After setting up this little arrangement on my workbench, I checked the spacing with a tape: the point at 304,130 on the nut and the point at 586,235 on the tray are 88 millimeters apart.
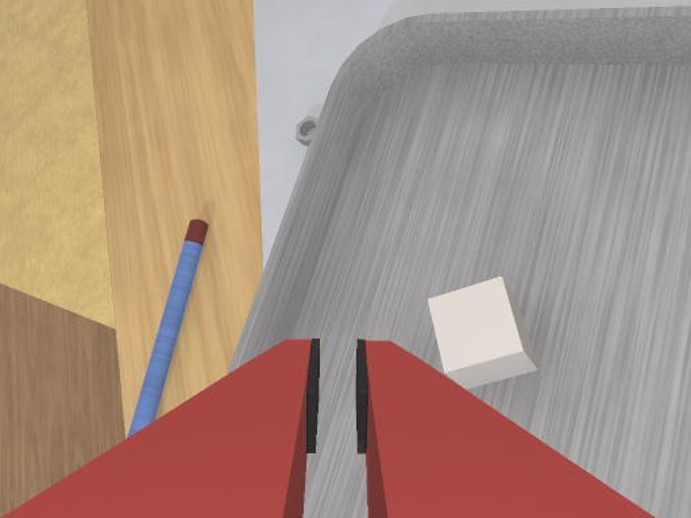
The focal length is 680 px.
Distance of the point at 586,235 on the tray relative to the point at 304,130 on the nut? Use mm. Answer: It's 88 millimeters, as stated.
